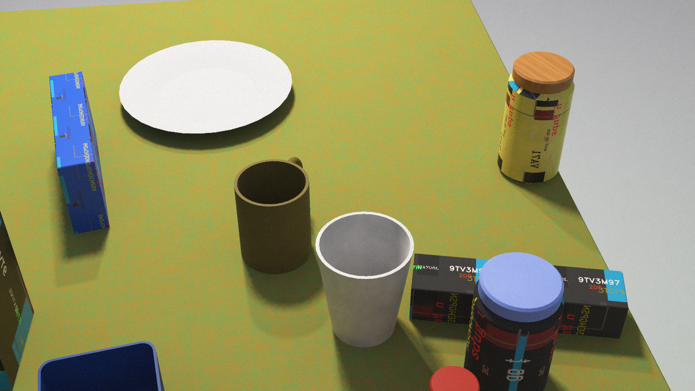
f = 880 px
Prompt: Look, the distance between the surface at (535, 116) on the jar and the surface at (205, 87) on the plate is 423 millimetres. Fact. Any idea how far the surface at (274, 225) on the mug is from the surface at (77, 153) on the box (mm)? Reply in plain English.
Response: I get 211 millimetres.

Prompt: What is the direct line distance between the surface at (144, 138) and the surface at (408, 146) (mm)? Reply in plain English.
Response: 306 millimetres

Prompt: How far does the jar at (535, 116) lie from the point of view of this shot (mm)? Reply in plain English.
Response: It's 886 millimetres away.

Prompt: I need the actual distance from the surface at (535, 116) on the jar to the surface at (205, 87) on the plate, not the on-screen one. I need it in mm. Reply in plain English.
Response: It's 423 millimetres, as stated.

